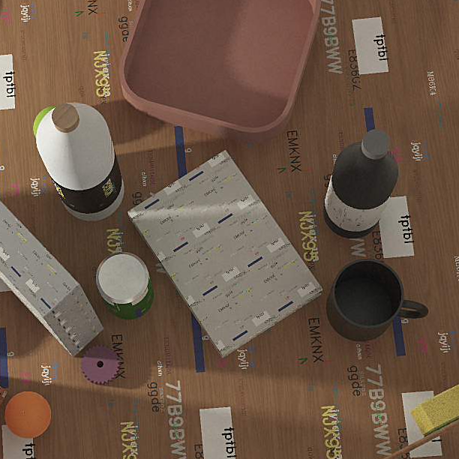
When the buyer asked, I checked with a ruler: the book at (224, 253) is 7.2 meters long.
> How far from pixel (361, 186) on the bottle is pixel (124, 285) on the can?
0.31 meters
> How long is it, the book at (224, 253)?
About 0.23 meters, going by the photo. Is 7.2 meters a typo?
